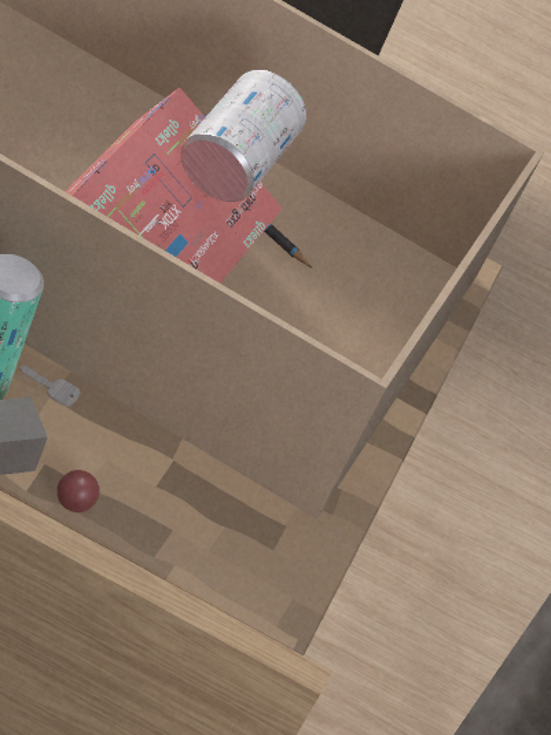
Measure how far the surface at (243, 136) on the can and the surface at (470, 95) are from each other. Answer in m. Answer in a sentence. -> The segment joining the surface at (243, 136) on the can and the surface at (470, 95) has a length of 1.9 meters.
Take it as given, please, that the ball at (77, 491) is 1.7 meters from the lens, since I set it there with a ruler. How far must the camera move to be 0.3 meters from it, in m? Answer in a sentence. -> That comes to 1.4 meters.
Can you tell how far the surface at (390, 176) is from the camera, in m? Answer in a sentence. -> The distance between the lens and the surface at (390, 176) is 2.1 meters.
